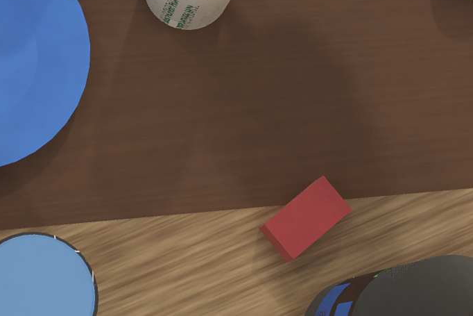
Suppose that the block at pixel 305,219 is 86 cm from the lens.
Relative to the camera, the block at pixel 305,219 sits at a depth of 86 cm.
